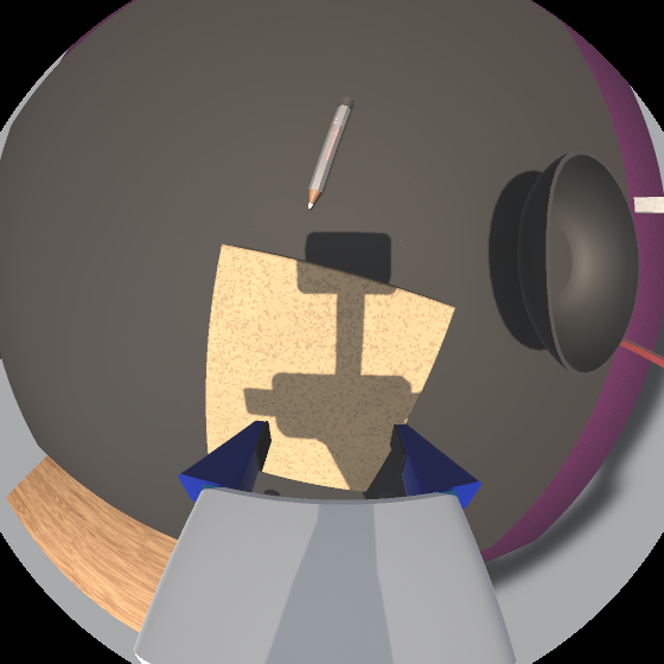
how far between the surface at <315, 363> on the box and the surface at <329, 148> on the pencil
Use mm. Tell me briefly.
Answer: About 129 mm, straight-line.
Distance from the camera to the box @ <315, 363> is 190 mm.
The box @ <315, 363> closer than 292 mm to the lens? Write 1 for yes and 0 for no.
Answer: 1
